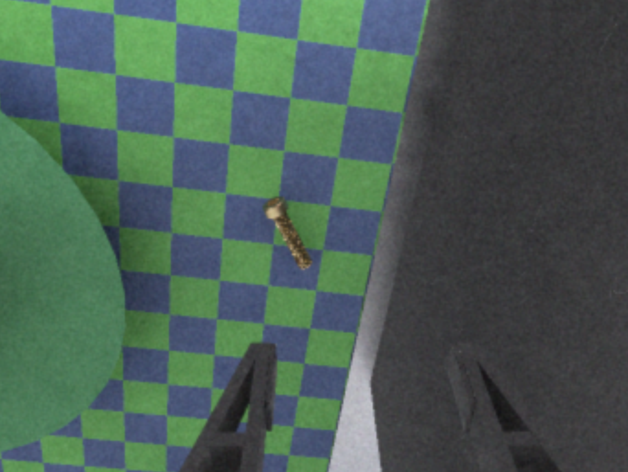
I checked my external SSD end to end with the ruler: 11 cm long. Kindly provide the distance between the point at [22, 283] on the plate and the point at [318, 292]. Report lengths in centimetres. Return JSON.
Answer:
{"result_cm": 15.9}
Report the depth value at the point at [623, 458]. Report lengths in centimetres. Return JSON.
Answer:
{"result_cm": 47.3}
